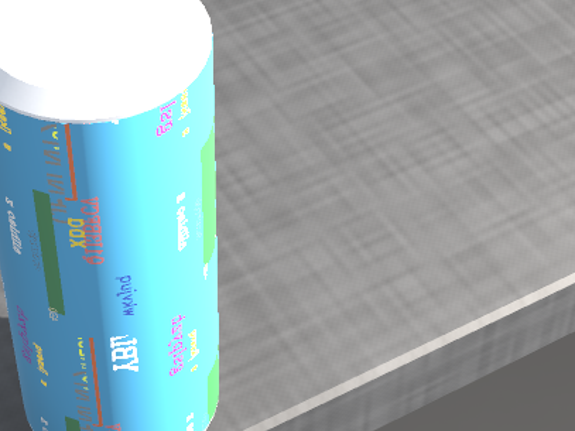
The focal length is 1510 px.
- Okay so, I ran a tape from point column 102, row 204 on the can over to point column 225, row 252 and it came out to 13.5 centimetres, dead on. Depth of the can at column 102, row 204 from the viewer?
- 32 centimetres
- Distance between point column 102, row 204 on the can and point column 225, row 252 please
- 13.5 centimetres
